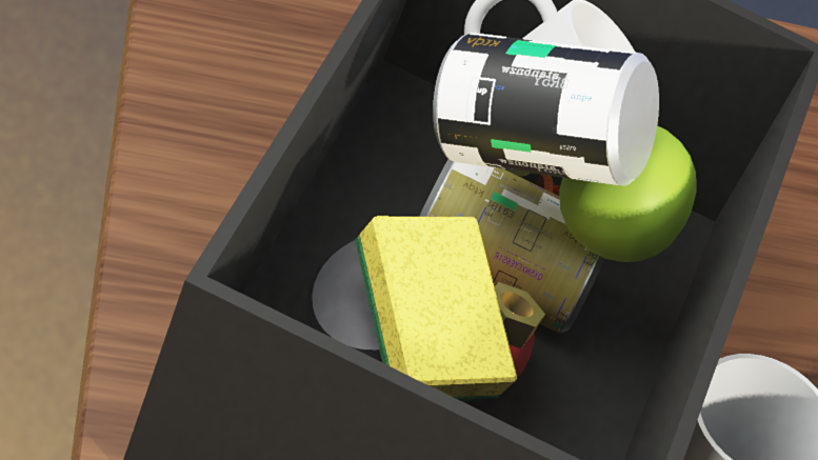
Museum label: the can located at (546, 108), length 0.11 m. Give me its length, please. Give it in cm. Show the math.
True size = 11.0 cm (as stated)
There's nothing to calculate: the length is 11.0 cm.
